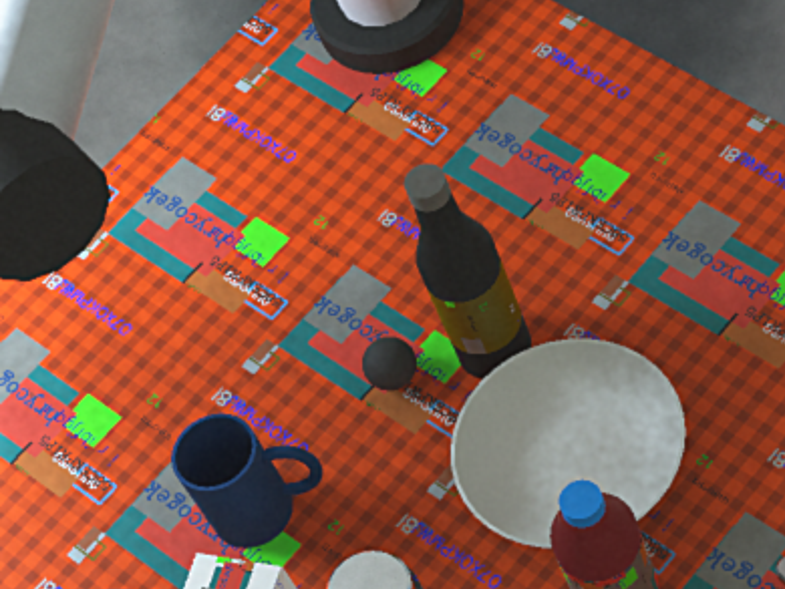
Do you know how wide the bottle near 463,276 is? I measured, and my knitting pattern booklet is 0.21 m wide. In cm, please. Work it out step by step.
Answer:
Depth ≈ 178.5 cm
Edge pixels: (426, 282), (496, 251)
Size in pixels = √((496 − 426)² + (282 − 251)²) = 77 px
Focal length ≈ 2420 px
Physical size = depth × size in pixels ÷ focal length = 178.5 × 77 ÷ 2420 = 5.7 cm
